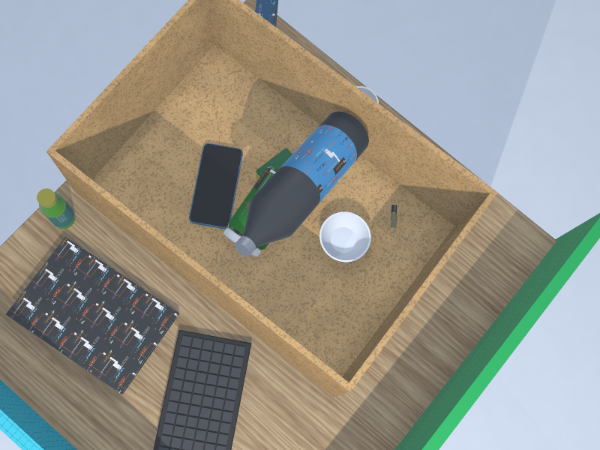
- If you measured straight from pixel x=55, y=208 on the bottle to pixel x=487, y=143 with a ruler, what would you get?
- about 1.58 metres
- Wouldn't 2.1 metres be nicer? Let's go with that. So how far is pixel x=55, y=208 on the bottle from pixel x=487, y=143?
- about 1.58 metres
